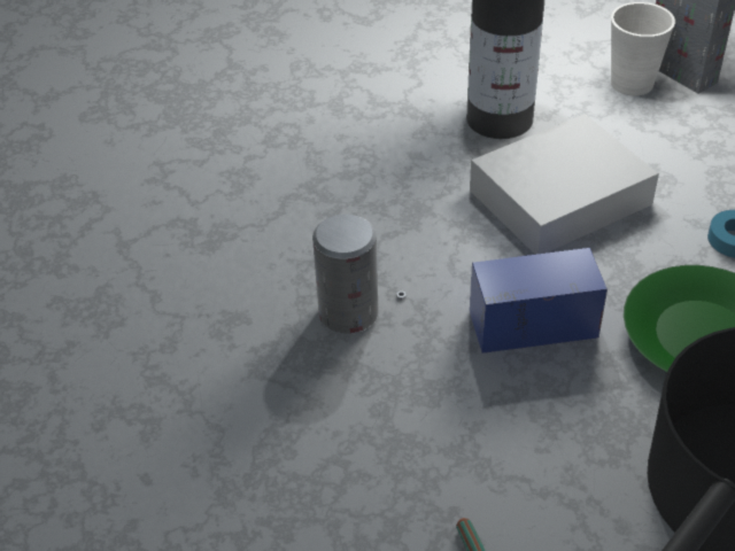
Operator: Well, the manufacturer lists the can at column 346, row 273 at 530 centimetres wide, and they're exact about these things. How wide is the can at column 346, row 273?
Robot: That 530 centimetres doesn't fit this picture. I'd estimate 6.3 centimetres.
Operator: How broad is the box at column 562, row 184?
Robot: About 18.1 centimetres across.
